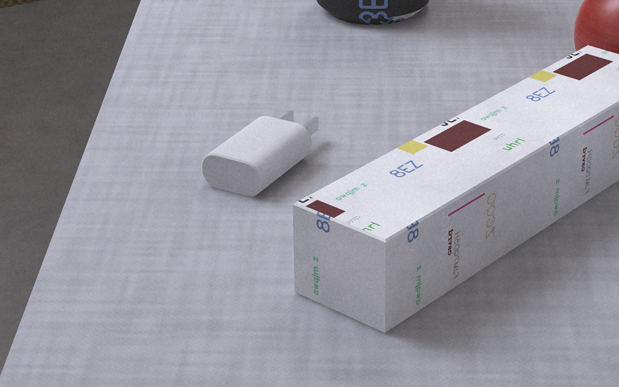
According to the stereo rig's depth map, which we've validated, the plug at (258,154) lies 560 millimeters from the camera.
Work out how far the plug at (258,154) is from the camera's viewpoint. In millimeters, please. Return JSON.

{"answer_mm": 560}

